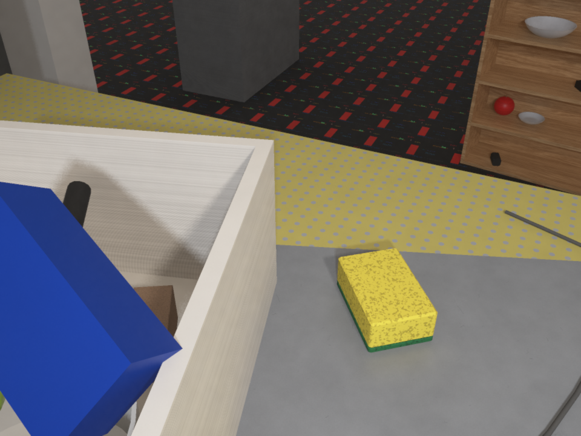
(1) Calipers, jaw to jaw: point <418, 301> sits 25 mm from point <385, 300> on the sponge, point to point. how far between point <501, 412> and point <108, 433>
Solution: 267 mm.
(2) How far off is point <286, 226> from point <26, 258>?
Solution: 345 mm.
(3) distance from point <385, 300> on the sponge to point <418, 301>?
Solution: 25 mm.
